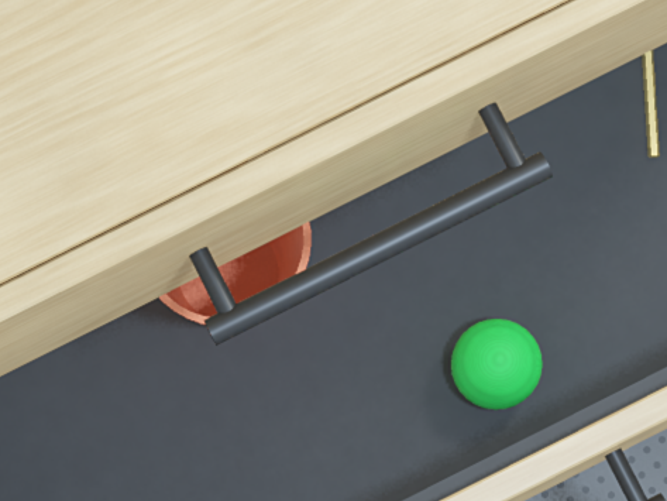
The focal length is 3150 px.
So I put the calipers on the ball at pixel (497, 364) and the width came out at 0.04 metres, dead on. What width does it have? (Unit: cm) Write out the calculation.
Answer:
Real span = 4.0 cm (your figure)
No estimate is needed, so the answer is 4.0 cm.
